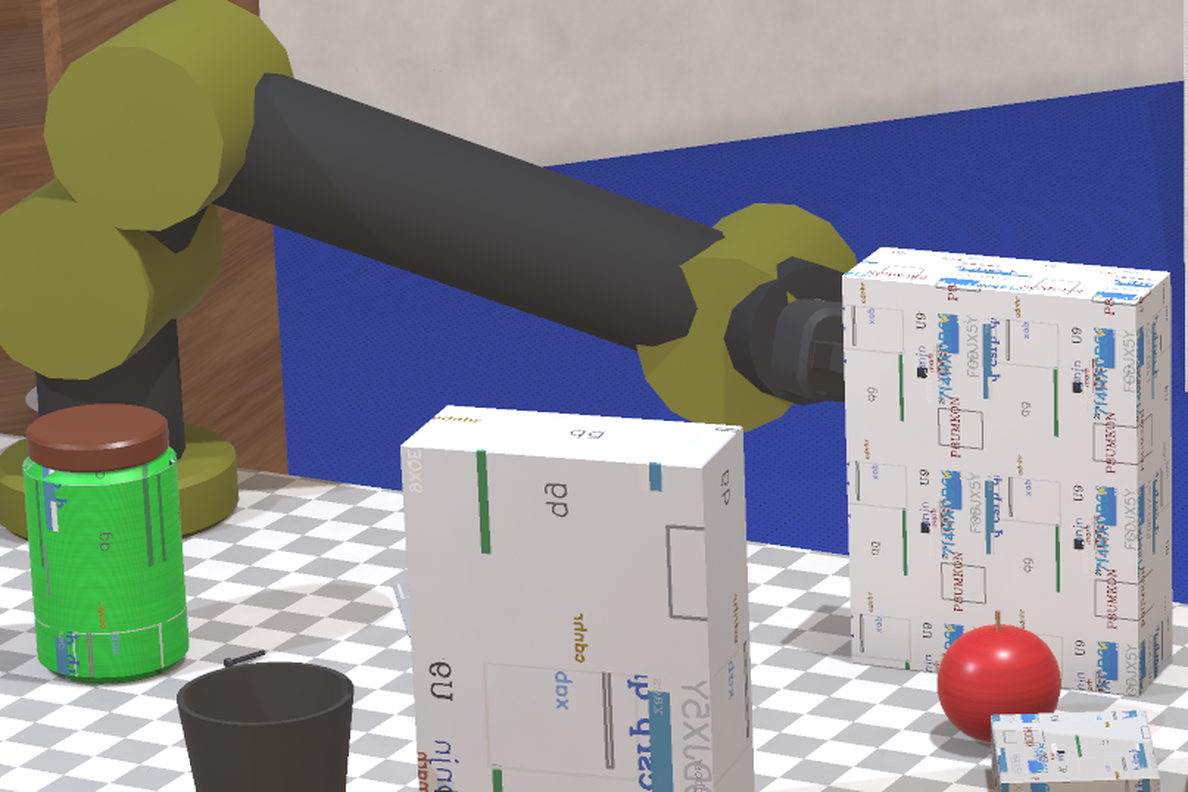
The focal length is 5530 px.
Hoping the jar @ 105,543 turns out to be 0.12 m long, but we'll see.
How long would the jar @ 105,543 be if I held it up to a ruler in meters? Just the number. 0.15
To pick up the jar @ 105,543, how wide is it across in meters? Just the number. 0.08
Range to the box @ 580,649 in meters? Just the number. 2.58
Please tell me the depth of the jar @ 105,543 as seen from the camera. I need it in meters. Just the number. 2.87
